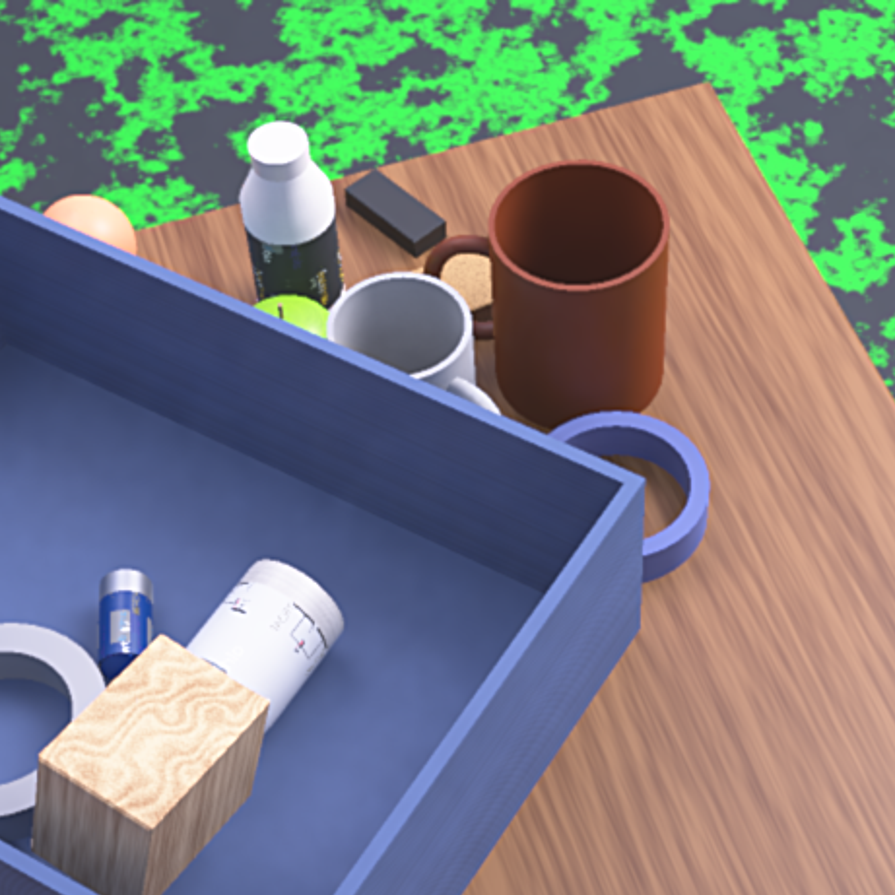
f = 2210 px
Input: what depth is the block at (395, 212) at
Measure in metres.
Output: The block at (395, 212) has a depth from the camera of 1.25 m.
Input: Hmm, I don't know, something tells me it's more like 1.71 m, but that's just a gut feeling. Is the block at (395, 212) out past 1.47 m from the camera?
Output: No
